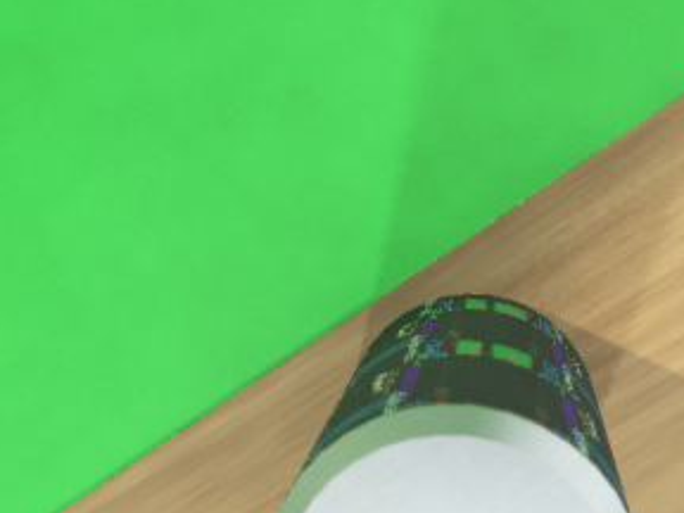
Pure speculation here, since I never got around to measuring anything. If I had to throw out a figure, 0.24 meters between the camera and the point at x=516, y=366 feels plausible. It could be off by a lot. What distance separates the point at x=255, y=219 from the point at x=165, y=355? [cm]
4.6 centimeters
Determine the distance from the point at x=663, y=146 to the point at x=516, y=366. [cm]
9.8 centimeters
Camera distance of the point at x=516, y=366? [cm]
22.9 centimeters
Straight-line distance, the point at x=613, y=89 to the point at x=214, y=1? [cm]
10.5 centimeters
